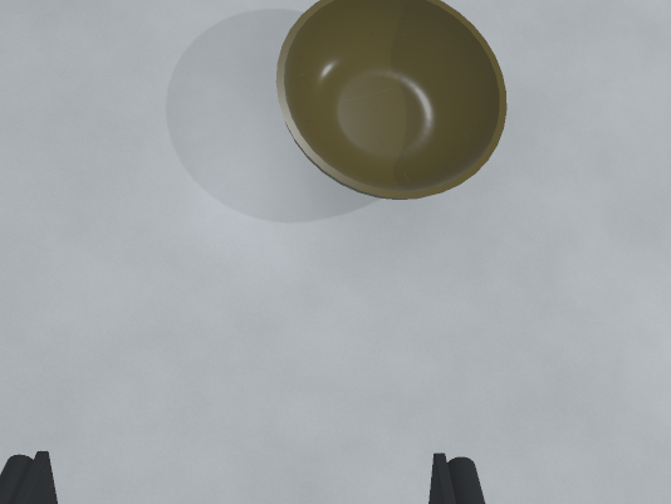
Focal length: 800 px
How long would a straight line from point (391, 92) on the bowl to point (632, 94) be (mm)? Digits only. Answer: 116
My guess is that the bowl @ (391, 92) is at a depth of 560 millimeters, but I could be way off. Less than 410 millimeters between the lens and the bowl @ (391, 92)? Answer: Yes
